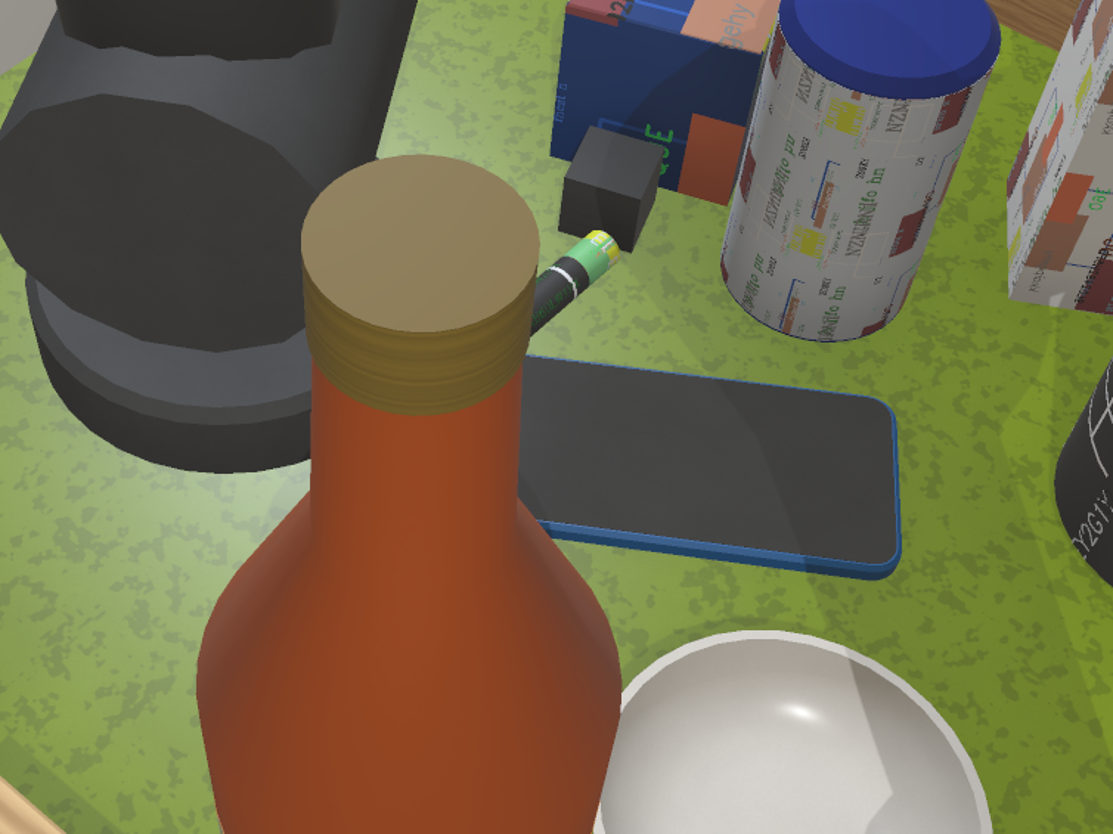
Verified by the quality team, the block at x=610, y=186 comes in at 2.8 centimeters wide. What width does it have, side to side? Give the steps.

Physical span ~ 2.8 cm (as stated)
No estimate is needed, so the answer is 2.8 cm.
